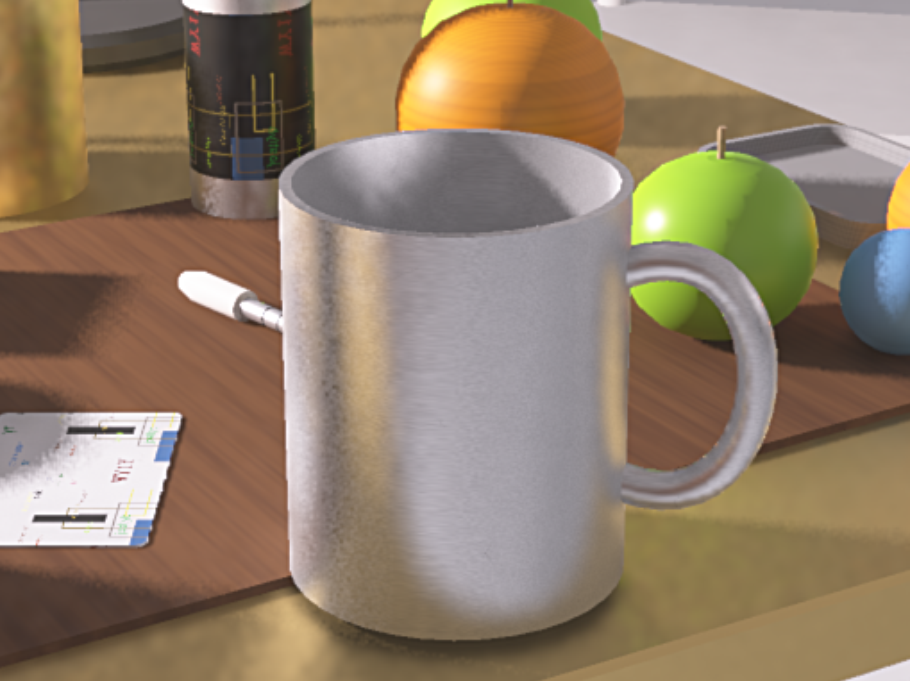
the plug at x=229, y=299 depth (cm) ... 75
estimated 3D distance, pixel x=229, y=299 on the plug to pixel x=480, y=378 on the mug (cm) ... 23
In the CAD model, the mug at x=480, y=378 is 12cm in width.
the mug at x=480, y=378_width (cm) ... 12
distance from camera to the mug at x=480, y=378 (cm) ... 54
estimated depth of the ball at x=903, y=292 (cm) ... 71
